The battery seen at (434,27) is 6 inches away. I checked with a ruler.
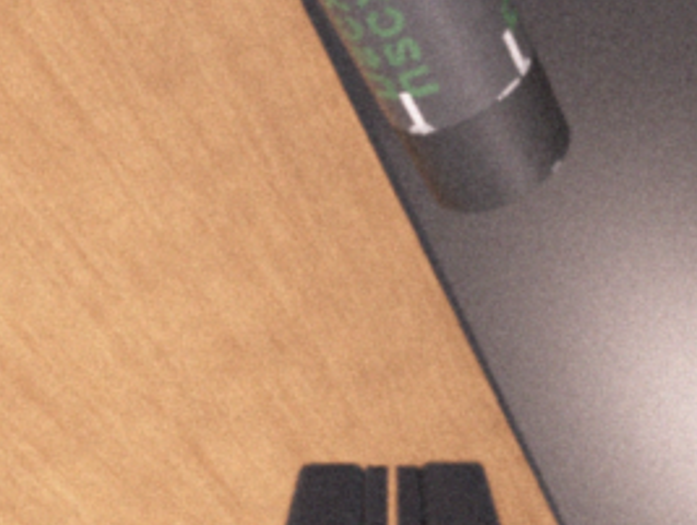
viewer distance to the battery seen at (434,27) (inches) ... 6
